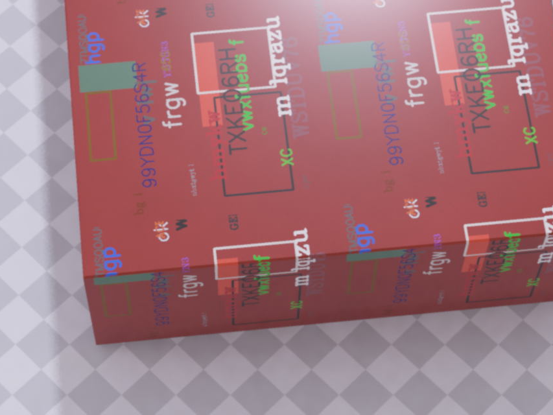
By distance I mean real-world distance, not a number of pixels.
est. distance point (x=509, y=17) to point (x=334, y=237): 122 mm
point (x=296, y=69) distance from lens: 704 mm
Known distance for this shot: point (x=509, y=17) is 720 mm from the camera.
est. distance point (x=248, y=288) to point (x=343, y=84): 89 mm
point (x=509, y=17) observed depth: 720 mm
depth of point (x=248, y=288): 690 mm
